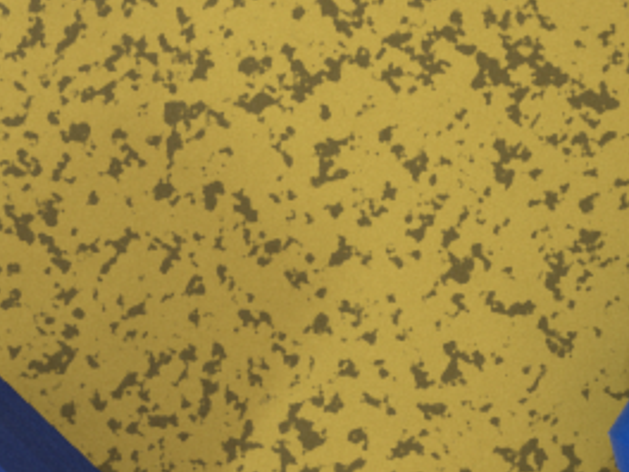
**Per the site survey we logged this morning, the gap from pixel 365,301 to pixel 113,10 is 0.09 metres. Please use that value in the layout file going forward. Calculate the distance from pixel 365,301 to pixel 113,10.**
0.09 metres.

